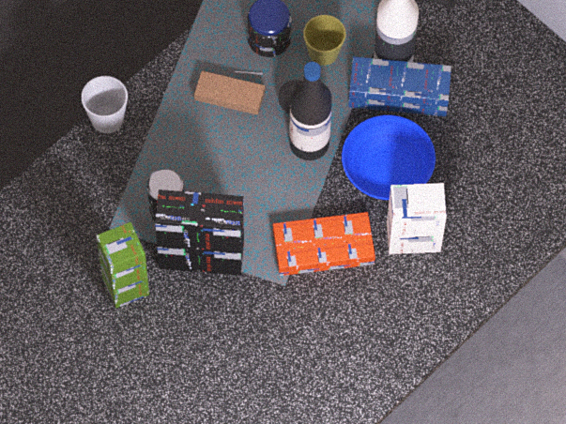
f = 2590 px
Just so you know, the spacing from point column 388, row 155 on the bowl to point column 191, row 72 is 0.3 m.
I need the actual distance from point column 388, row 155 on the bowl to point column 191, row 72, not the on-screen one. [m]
0.3
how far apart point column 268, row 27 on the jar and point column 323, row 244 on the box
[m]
0.3
